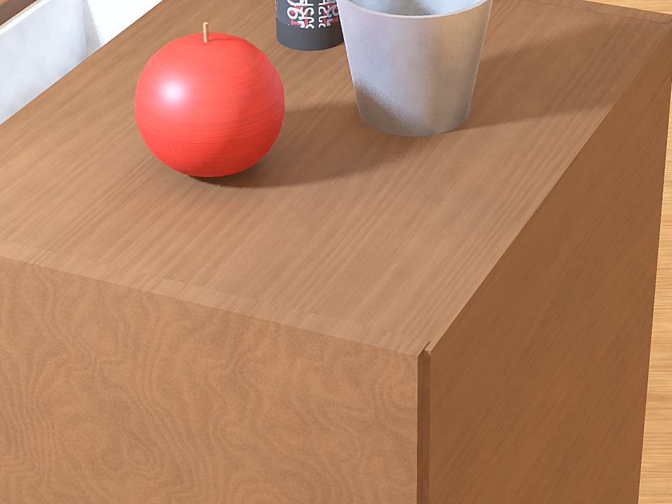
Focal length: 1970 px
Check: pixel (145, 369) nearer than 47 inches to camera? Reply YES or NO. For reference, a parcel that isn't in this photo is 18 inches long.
YES
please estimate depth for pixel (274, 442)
~37.7 inches
